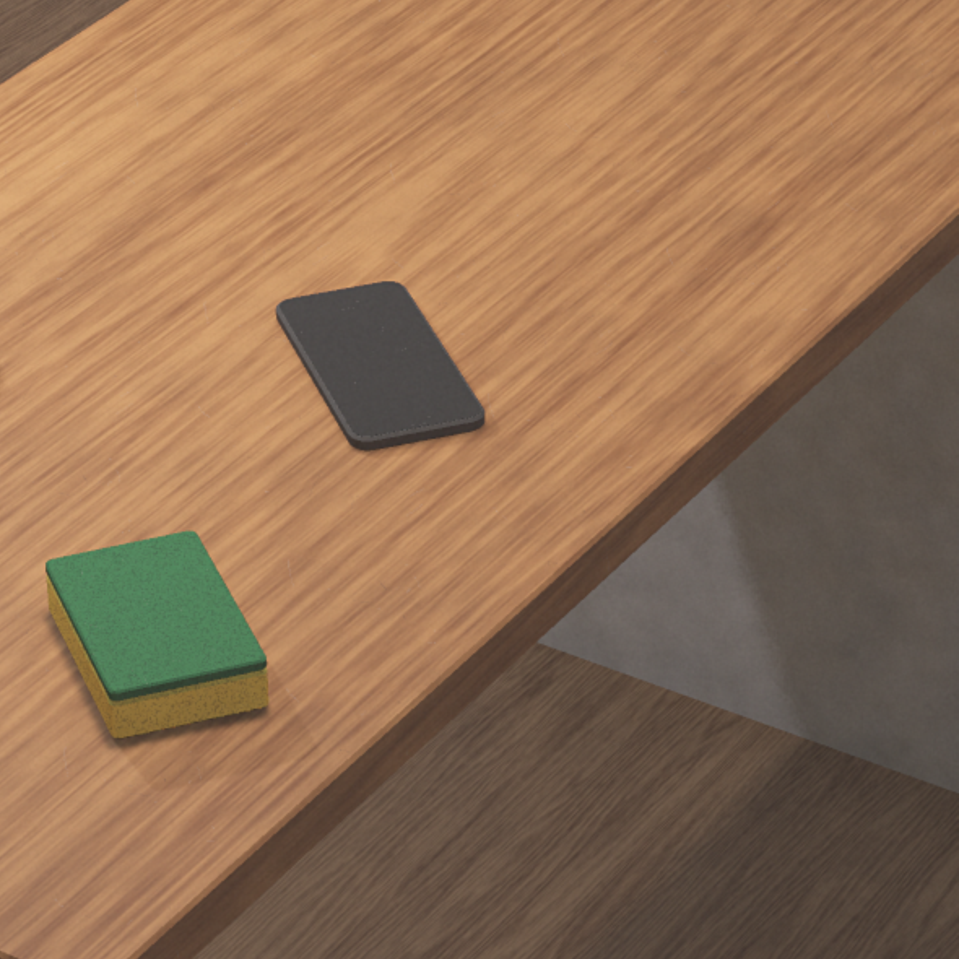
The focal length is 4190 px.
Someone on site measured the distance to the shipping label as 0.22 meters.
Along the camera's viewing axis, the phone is 2.12 meters out.
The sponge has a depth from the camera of 1.9 meters.
